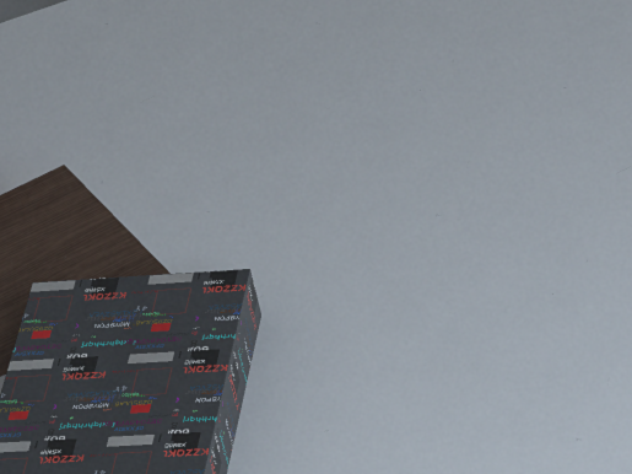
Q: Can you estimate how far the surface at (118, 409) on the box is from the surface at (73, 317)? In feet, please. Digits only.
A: 0.5
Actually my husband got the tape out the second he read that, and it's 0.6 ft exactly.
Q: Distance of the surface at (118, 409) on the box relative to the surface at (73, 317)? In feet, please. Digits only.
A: 0.6
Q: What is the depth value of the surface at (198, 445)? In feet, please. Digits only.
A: 14.2
